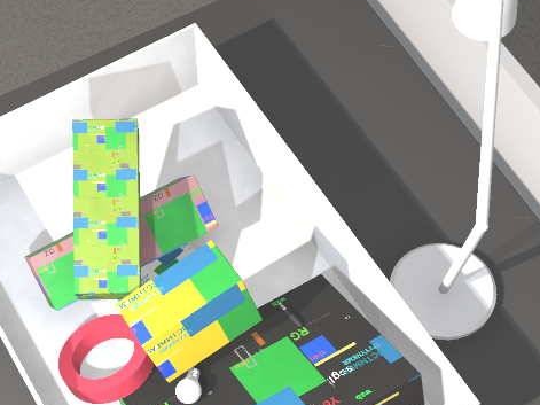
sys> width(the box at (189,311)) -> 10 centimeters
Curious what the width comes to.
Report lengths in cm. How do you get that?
True size ≈ 10.0 cm, as given
Answer: 10.0 cm
